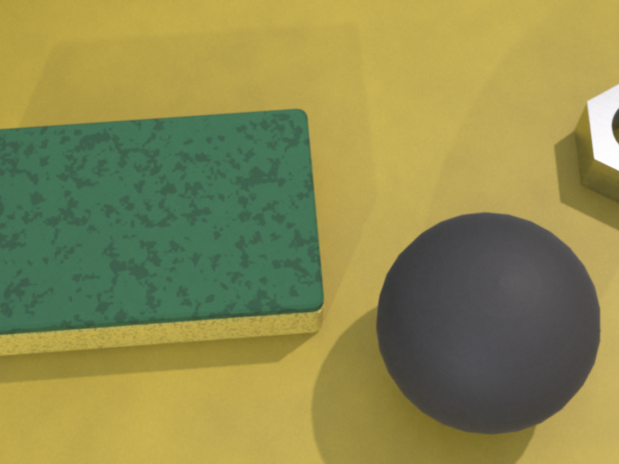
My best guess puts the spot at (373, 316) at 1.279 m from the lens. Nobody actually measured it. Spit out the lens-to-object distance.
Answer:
The spot at (373, 316) sits about 0.368 m away.
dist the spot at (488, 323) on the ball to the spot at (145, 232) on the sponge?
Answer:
Roughly 0.116 m.
